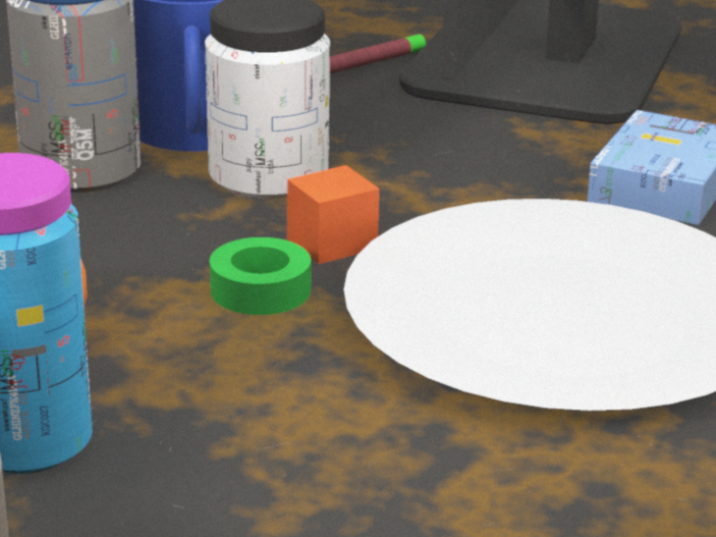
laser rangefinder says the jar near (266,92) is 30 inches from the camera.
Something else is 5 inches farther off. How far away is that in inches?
35 inches
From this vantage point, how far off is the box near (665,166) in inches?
30.7 inches
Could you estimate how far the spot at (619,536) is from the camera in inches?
22.2 inches
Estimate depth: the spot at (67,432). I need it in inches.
23.1 inches
